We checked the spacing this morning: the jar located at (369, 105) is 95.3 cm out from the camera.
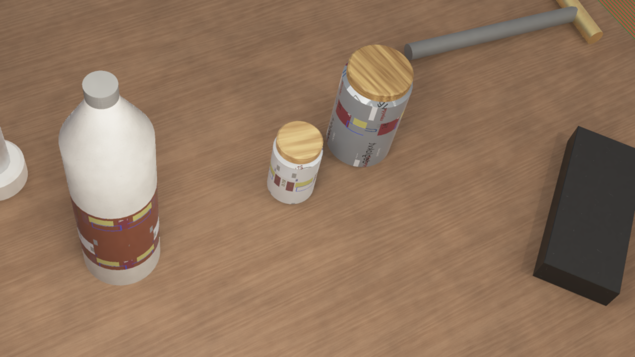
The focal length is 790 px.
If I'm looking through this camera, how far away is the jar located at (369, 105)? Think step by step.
Distance from the camera = 95.3 cm (as stated)
There's nothing to calculate: the depth is 95.3 cm.
